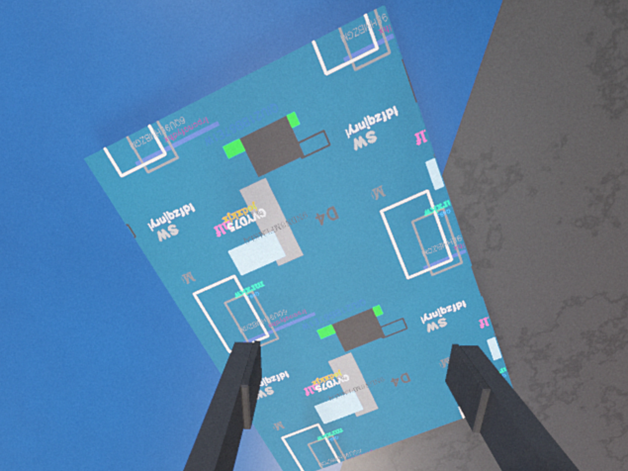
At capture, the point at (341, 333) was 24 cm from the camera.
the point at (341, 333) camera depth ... 24 cm
